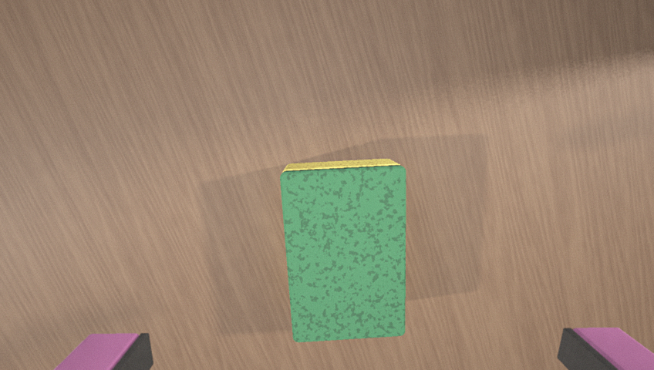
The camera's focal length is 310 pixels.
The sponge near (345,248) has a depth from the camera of 0.152 m.
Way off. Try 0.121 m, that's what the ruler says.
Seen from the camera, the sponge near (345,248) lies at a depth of 0.121 m.
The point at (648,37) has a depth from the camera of 0.131 m.
